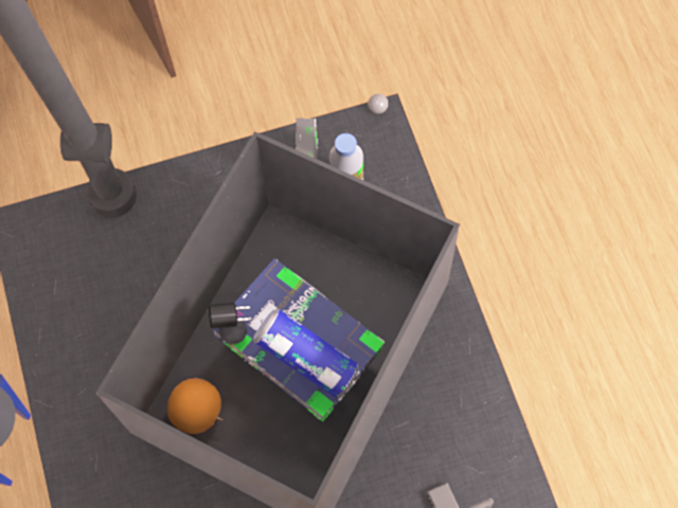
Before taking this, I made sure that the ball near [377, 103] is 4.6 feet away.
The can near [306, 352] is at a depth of 3.8 feet.
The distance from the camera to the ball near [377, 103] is 4.6 feet.
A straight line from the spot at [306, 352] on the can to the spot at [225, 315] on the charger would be 0.3 feet long.
